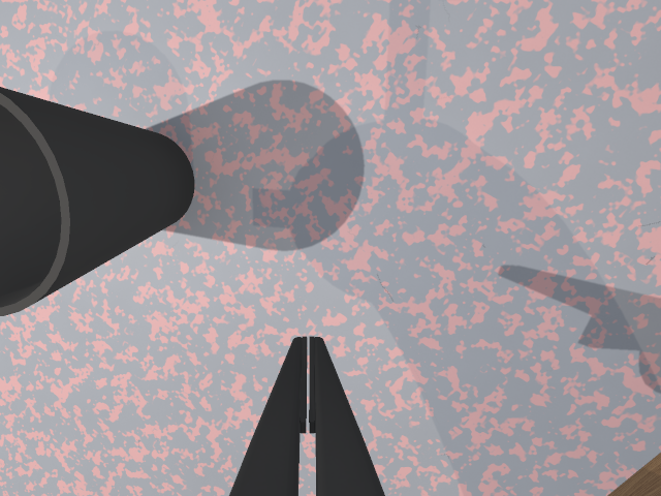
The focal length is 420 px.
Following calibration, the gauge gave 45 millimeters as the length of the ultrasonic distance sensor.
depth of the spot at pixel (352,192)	217 millimeters.
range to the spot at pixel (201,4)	207 millimeters.
